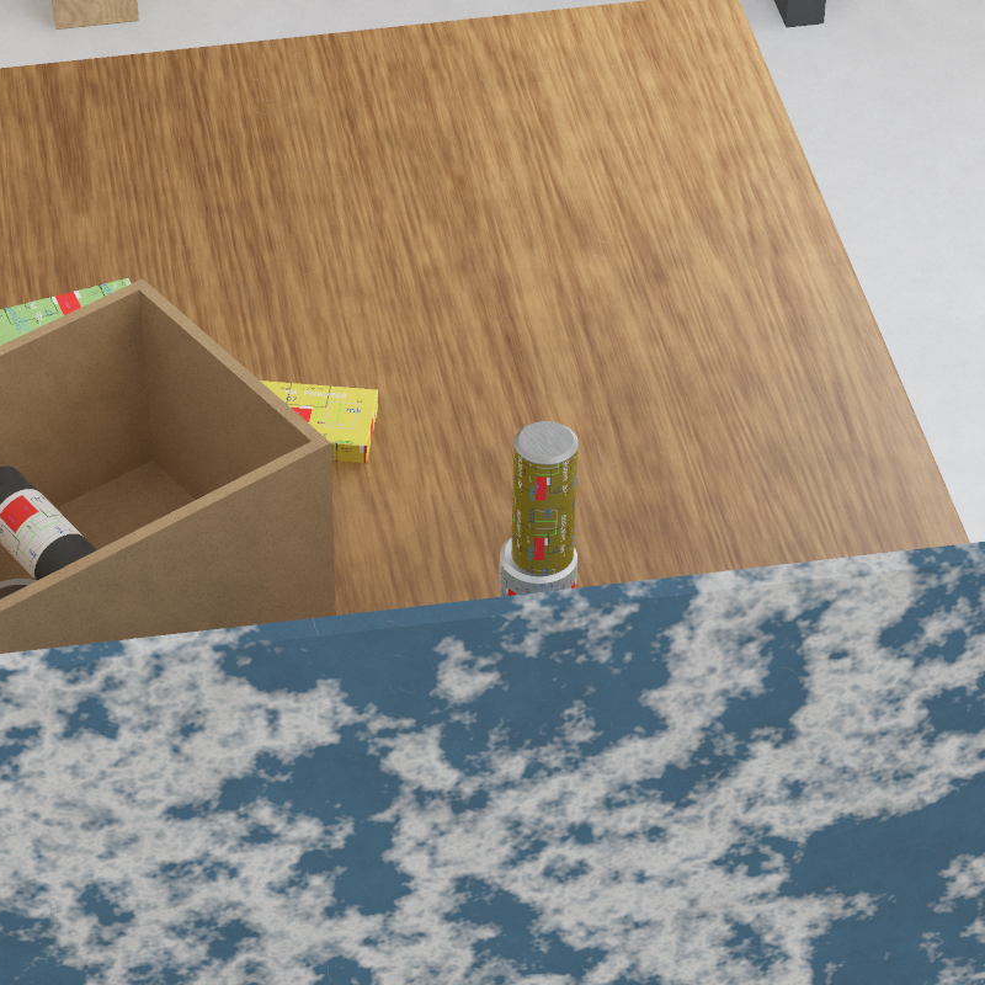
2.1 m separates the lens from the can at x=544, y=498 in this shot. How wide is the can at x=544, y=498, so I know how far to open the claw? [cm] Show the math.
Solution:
Depth ≈ 210.0 cm (from the question)
Opposite edges: (512, 497), (575, 498)
Size in pixels = √((575 - 512)² + (498 - 497)²) = 63 px
Focal length ≈ 3220 px
Actual size = depth × size in pixels / focal length = 210.0 × 63 / 3220 = 4.1 cm
